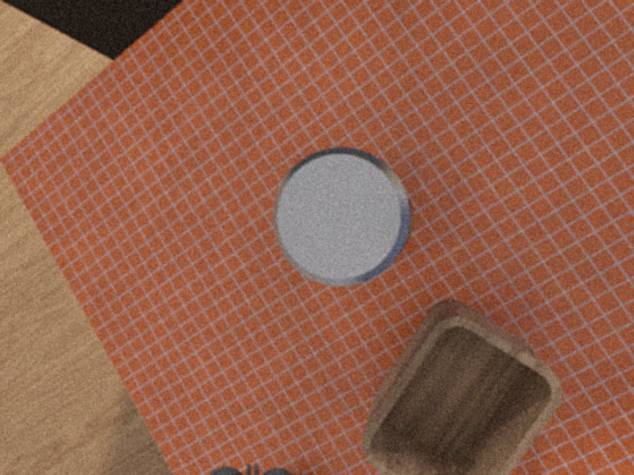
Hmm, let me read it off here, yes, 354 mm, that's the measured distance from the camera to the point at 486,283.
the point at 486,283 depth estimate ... 354 mm
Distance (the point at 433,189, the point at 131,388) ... 331 mm
